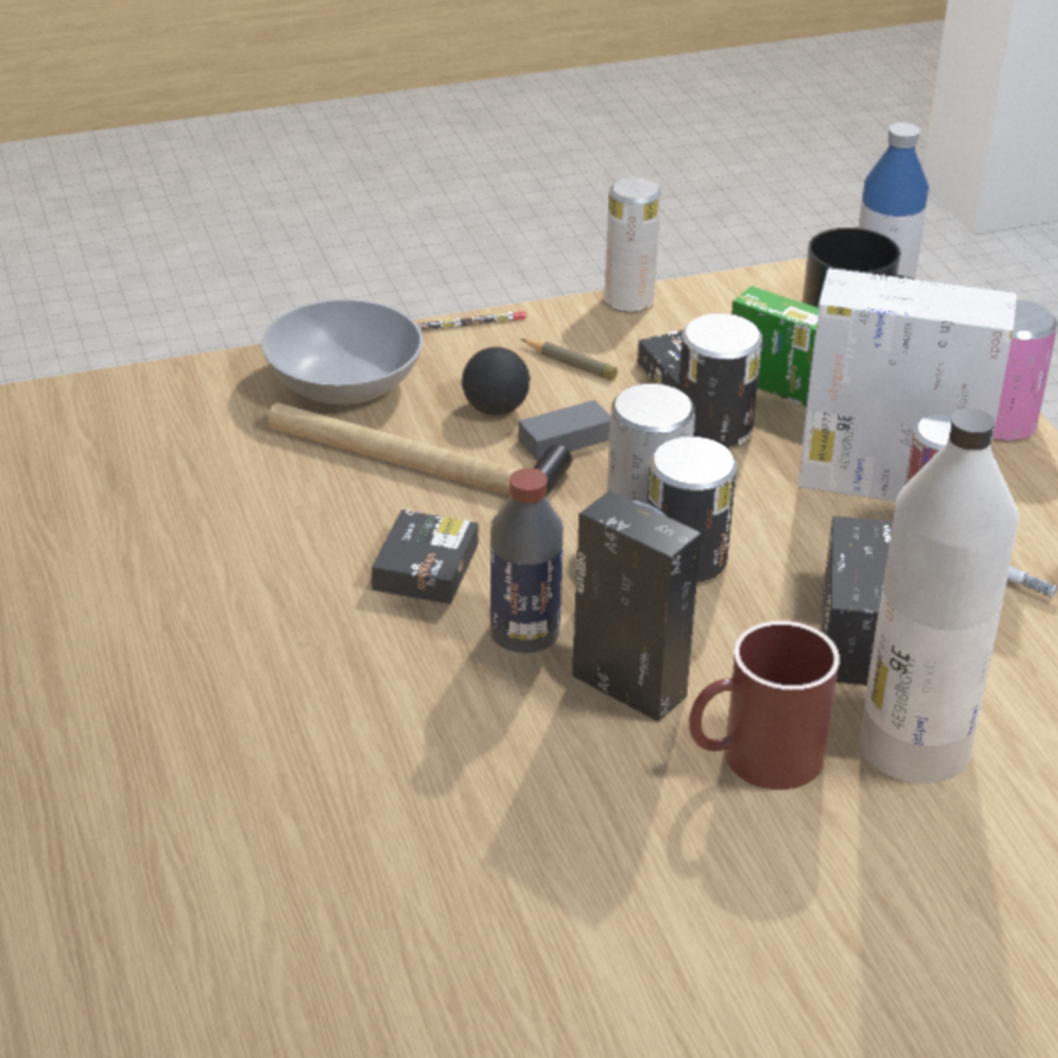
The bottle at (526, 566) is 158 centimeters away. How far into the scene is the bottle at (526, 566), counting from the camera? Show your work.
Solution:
Distance = 158.0 cm (from the question)
So the depth is 158.0 cm.
